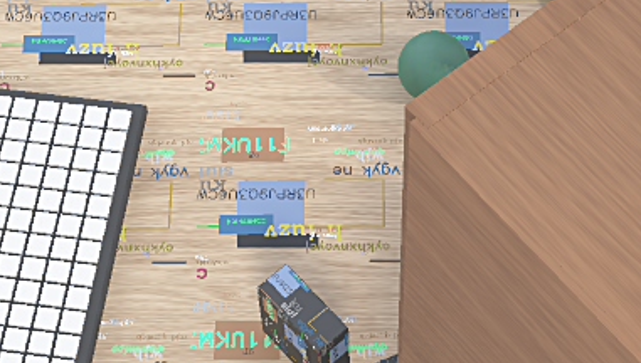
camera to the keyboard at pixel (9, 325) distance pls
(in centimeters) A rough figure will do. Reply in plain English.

129 cm or so.

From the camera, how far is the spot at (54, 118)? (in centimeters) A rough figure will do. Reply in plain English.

I'd estimate 137 cm.

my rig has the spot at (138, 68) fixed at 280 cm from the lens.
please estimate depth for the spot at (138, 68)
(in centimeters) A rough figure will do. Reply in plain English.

That's given as 280 cm.

